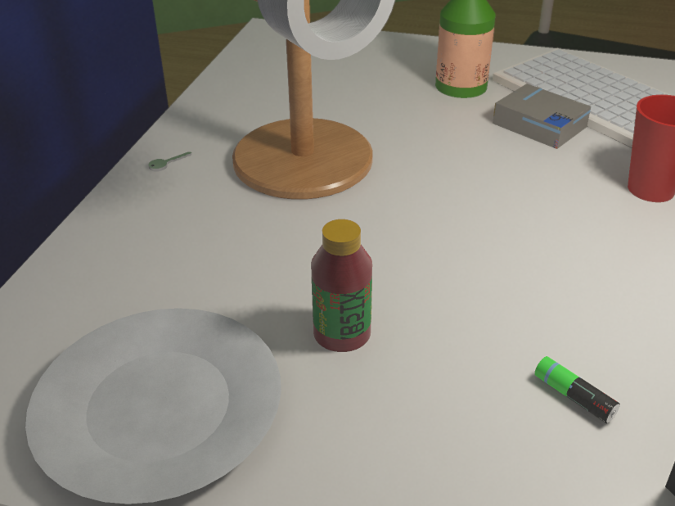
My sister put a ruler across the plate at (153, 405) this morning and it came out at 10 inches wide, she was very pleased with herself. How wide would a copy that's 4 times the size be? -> That comes to 40 inches.
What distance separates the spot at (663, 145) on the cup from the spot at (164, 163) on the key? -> From the spot at (663, 145) on the cup to the spot at (164, 163) on the key it is 28.4 inches.
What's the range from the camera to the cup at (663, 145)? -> The cup at (663, 145) sits 41.7 inches from the camera.
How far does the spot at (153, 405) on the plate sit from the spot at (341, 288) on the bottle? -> A straight line from the spot at (341, 288) on the bottle to the spot at (153, 405) on the plate would be 9.1 inches long.
